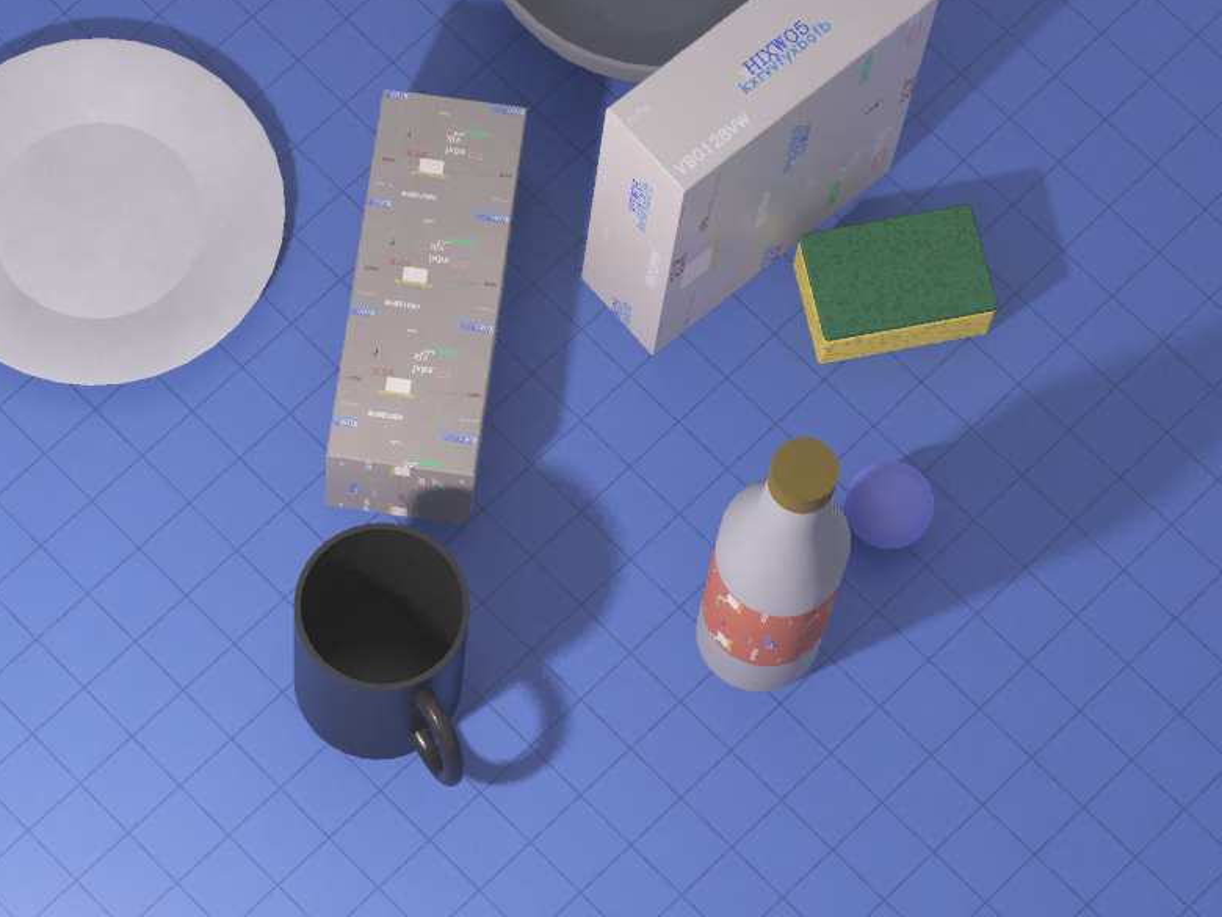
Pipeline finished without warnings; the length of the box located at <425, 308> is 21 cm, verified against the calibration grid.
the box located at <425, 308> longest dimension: 21 cm.
